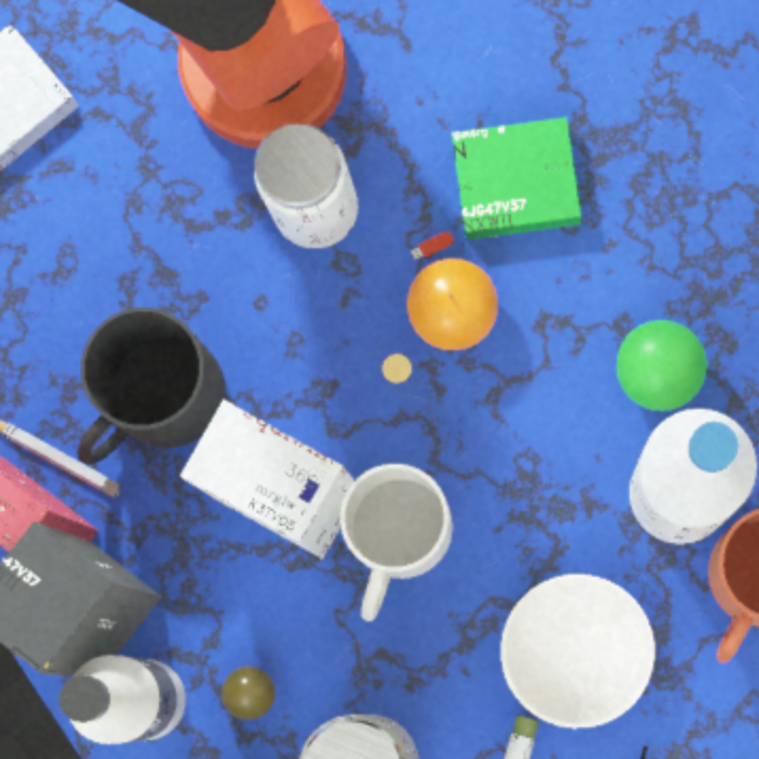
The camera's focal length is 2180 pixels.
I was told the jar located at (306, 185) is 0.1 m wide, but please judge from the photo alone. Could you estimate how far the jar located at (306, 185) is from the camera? 1.52 m.
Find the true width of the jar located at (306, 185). 0.06 m.
